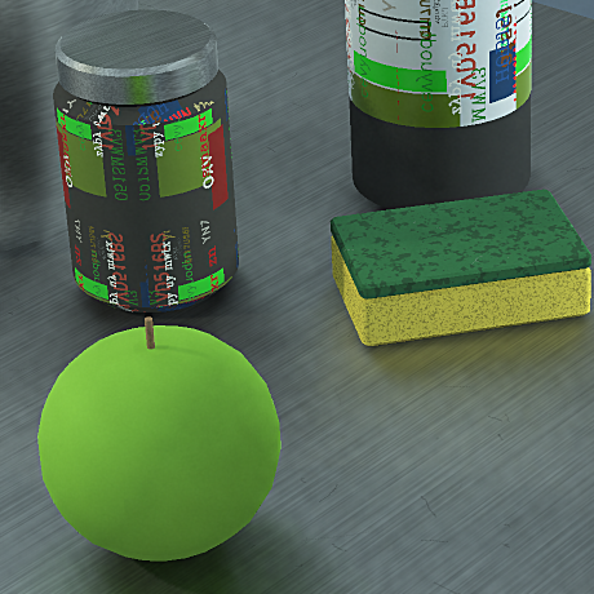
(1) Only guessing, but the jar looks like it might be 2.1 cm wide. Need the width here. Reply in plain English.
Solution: It measures about 6.4 cm.
